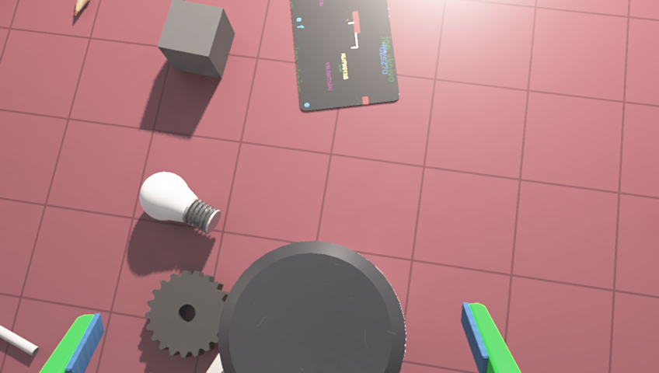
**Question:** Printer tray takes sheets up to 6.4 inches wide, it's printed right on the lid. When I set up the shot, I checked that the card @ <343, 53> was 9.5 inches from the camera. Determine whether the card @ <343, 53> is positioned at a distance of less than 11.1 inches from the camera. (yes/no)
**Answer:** Yes.

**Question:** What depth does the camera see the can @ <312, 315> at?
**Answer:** About 4.8 inches.

